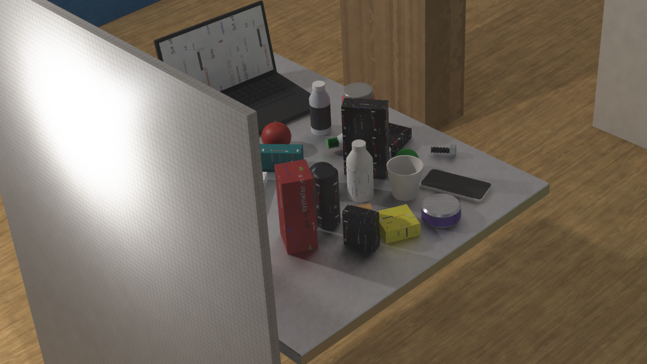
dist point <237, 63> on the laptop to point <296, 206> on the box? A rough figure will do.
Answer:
About 0.7 metres.
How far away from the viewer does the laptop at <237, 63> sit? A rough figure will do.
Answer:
The laptop at <237, 63> sits about 3 metres away.
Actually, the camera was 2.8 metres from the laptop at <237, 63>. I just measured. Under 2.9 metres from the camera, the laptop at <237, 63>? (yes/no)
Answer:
yes
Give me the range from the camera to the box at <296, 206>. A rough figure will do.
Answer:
The camera is 2.2 metres from the box at <296, 206>.
